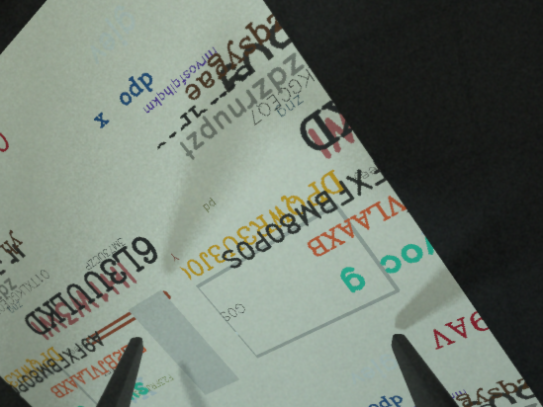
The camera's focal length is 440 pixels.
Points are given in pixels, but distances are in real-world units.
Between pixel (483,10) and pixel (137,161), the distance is 11.6 centimeters.
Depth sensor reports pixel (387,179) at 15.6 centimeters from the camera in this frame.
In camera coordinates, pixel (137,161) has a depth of 16.8 centimeters.
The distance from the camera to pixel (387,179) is 15.6 centimeters.
